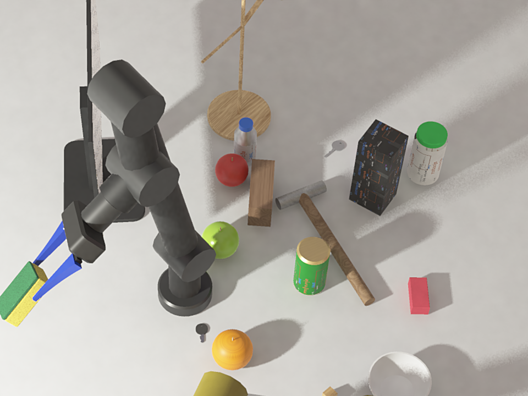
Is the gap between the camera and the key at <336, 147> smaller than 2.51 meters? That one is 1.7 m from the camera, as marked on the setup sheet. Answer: Yes
